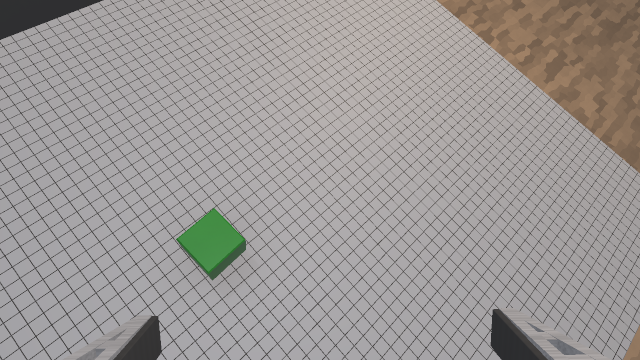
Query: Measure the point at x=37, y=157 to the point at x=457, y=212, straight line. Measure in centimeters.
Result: around 32 cm
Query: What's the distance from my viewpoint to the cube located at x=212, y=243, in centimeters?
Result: around 21.9 cm
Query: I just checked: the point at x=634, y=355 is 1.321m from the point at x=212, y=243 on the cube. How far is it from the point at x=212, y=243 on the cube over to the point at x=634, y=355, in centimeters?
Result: 132.1 cm
